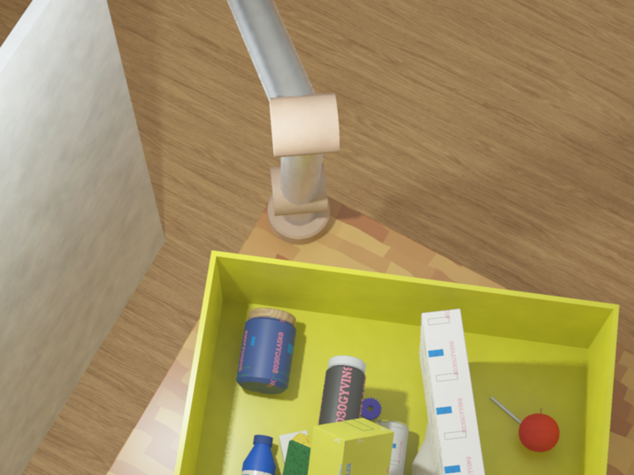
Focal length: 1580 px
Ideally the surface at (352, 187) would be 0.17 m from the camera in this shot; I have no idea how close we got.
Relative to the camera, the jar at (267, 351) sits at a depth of 2.41 m.
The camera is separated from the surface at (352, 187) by 3.44 m.
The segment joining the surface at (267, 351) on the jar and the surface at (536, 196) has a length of 1.19 m.
